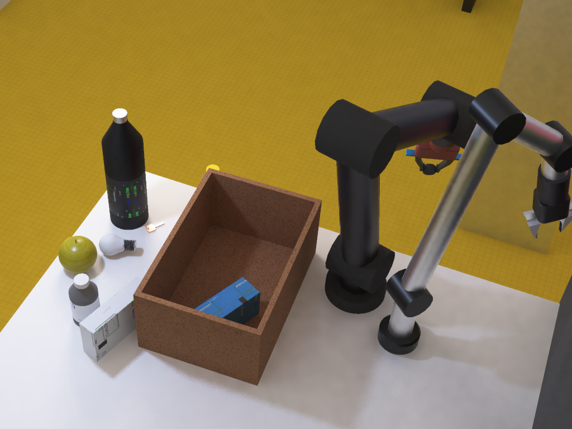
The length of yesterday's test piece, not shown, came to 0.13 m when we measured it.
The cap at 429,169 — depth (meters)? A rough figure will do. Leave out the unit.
2.1
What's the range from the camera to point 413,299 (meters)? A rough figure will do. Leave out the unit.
1.8
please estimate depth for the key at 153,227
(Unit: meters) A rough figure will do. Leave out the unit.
2.1
